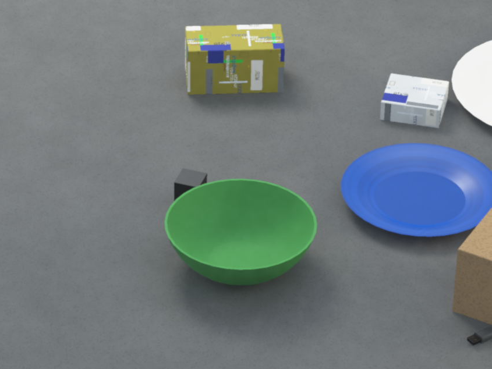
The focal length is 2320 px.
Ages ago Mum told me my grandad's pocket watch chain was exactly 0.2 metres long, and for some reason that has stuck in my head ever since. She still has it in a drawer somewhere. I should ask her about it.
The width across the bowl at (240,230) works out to 0.2 metres.
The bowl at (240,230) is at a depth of 2.9 metres.
